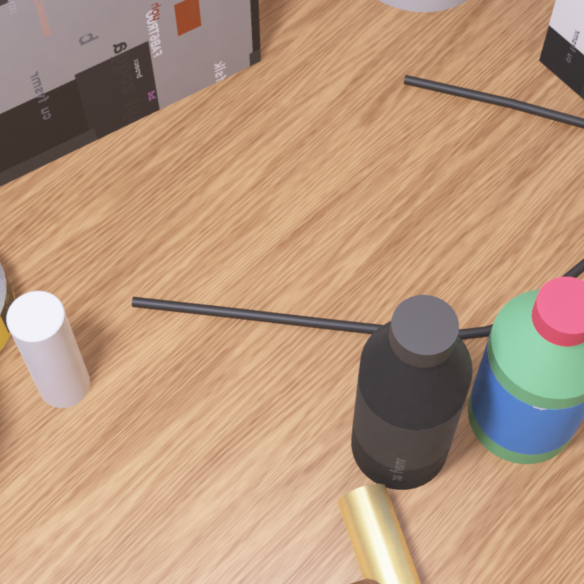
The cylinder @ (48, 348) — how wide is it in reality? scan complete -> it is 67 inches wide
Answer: About 1.1 inches, going by the photo. Is 67 inches a typo?
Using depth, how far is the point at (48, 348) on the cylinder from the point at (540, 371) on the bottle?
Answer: roughly 9.6 inches
